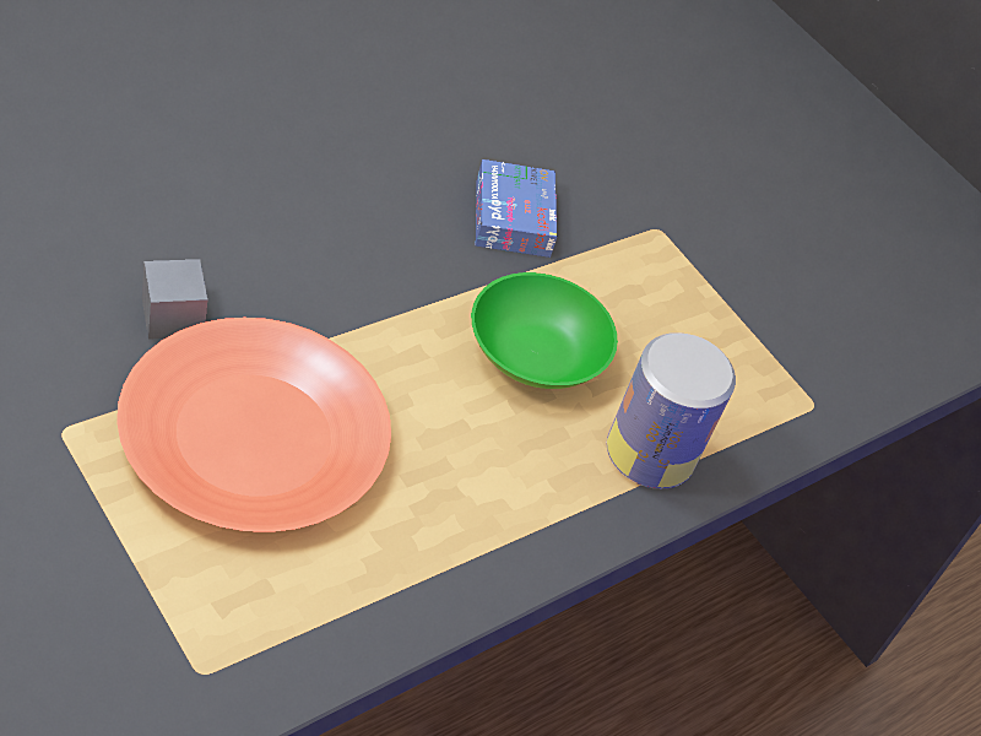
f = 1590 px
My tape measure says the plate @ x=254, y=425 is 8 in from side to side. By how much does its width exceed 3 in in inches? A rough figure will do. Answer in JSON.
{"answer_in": 5}
